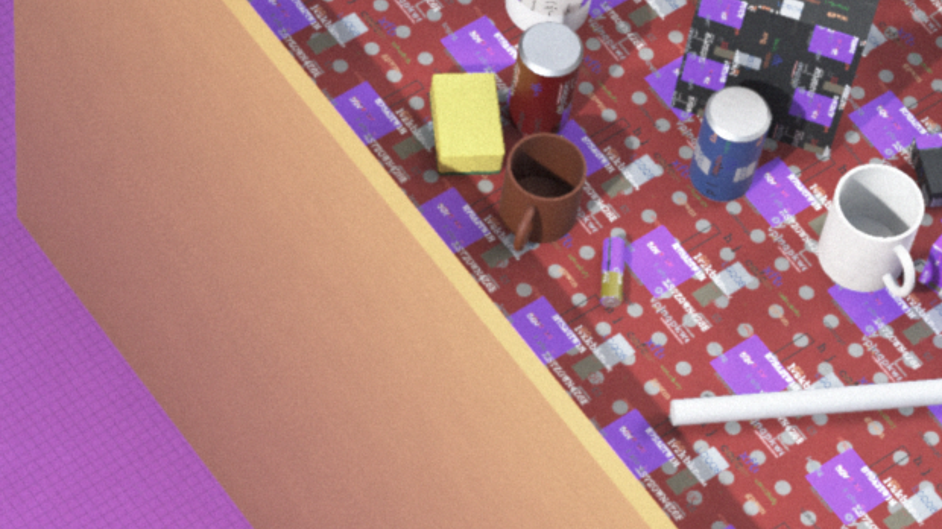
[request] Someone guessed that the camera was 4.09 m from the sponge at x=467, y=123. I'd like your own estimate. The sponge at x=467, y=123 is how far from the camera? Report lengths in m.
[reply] 3.7
